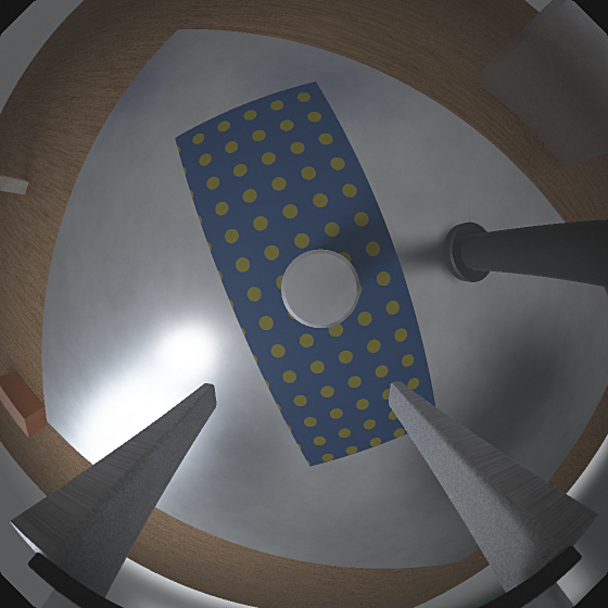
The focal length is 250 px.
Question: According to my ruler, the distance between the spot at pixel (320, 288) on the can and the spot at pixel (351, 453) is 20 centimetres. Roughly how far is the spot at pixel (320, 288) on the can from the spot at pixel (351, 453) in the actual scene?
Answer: 20 centimetres.

